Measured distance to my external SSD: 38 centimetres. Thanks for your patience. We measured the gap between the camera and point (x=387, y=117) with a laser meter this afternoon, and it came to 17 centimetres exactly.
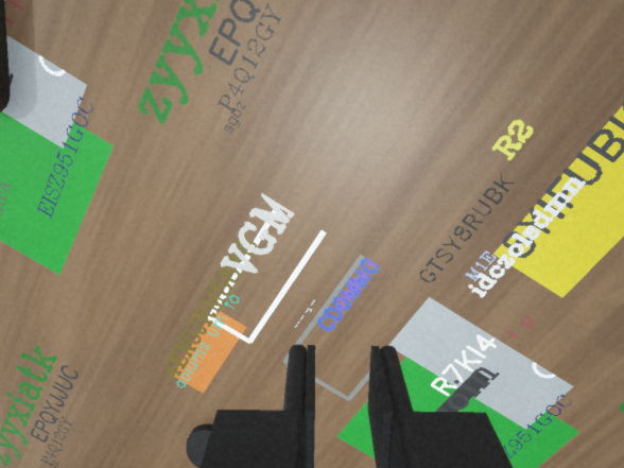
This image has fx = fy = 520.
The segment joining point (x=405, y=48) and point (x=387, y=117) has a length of 2.2 centimetres.
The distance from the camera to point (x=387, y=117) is 17 centimetres.
